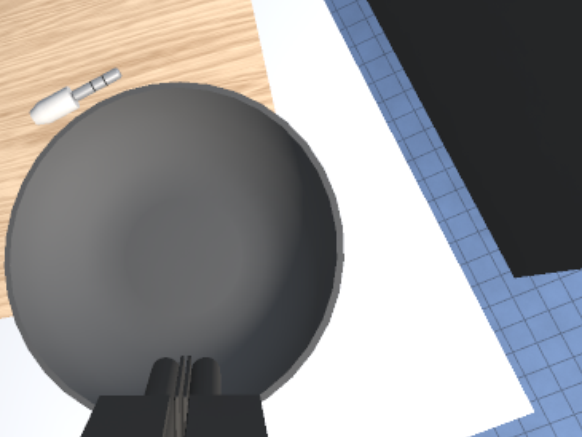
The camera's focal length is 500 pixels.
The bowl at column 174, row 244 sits 25.6 centimetres from the camera.
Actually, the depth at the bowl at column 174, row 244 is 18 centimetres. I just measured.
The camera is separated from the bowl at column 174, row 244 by 18 centimetres.
